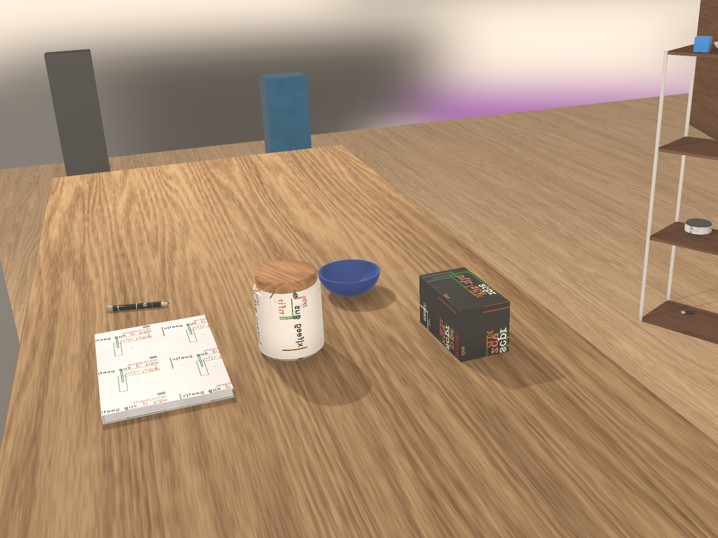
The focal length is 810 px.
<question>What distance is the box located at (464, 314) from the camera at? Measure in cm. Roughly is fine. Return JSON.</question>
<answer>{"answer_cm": 102}</answer>
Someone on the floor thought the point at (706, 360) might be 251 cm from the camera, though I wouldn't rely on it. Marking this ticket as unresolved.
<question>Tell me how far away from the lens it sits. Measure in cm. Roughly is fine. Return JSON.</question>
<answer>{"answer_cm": 257}</answer>
